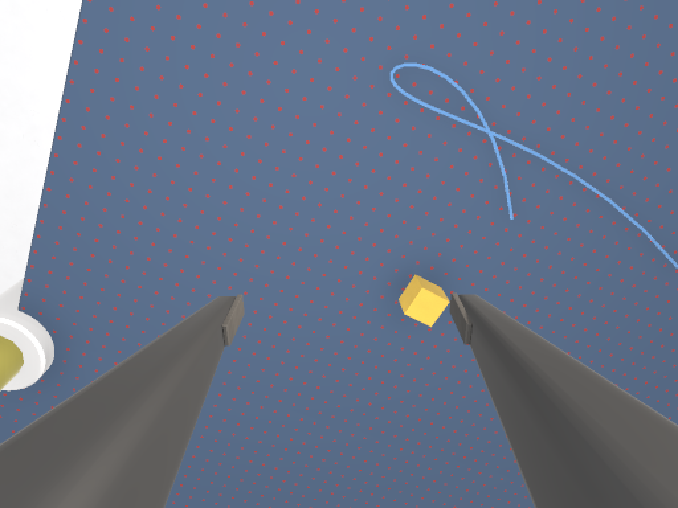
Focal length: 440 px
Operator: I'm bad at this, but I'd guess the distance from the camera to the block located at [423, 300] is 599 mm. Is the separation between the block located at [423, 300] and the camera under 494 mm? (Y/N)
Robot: Y
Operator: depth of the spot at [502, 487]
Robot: About 581 mm
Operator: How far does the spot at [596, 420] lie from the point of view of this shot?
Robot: About 63 mm
